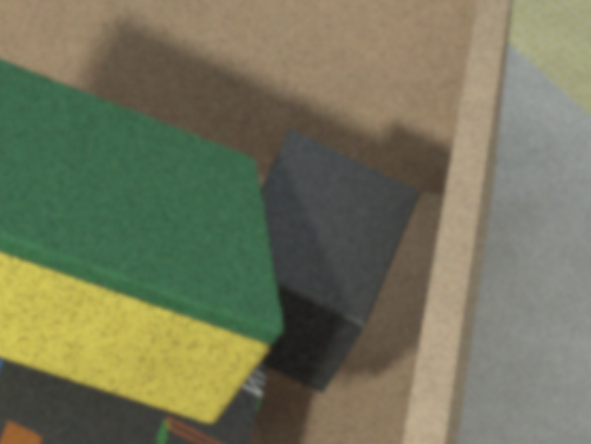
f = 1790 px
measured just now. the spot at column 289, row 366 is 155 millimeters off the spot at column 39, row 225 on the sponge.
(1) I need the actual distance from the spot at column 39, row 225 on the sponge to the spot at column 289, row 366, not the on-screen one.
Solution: 155 millimeters
